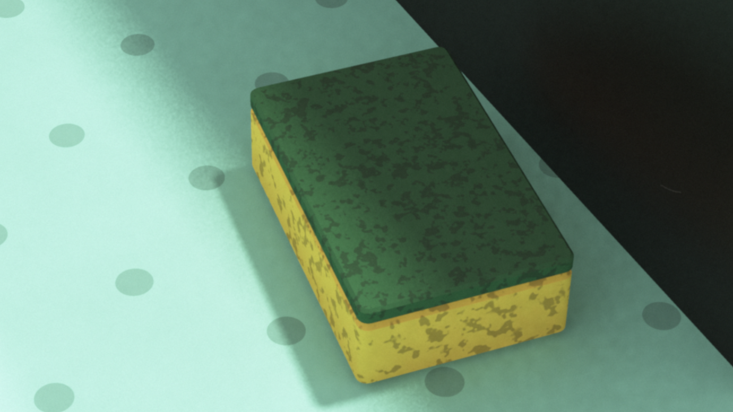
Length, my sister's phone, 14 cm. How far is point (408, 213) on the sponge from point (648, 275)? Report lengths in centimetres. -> Roughly 8.1 centimetres in a straight line.
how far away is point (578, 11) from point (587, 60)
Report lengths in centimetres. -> They're about 1.6 centimetres apart.
